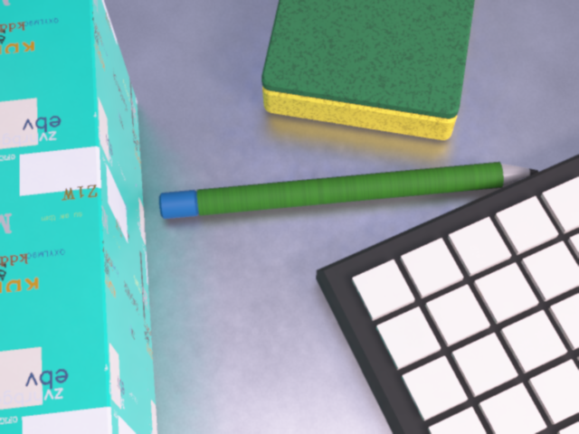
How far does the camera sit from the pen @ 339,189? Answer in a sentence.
I'd estimate 361 mm.
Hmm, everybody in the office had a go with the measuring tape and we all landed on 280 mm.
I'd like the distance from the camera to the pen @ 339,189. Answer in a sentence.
It's 280 mm.
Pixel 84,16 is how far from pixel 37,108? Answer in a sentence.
I get 26 mm.
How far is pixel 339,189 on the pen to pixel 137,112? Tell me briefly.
Straight line: 67 mm.
